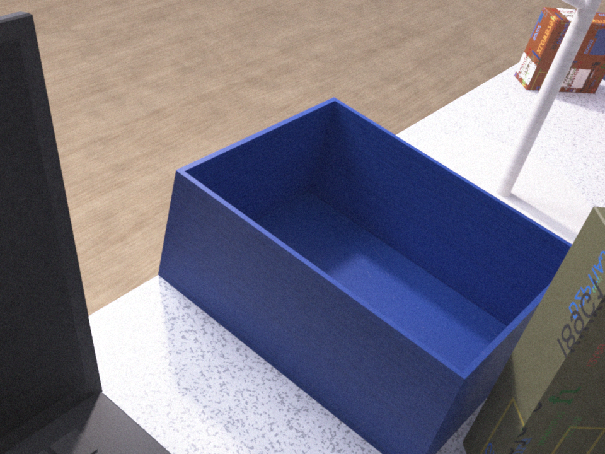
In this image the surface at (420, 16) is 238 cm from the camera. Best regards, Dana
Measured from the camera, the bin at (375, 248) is 53 cm away.
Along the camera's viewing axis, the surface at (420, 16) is 238 cm out.
